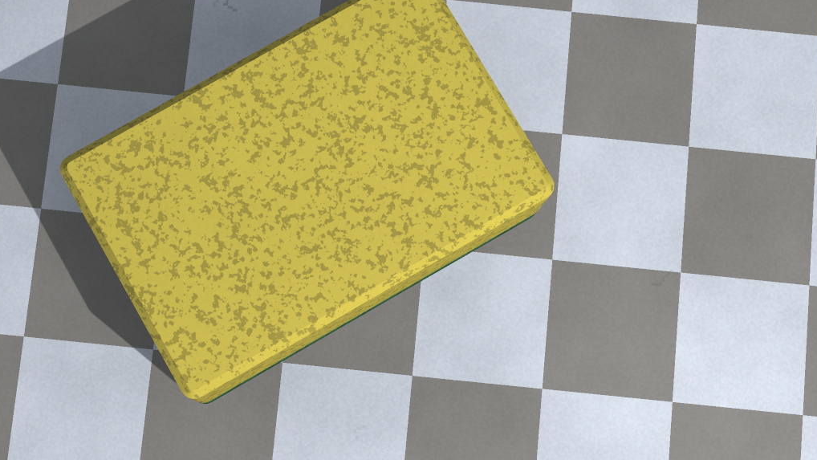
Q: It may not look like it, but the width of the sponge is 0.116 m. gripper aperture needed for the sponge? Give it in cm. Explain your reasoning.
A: Physical size ≈ 11.6 cm (given)
There's nothing to calculate: the width is 11.6 cm.
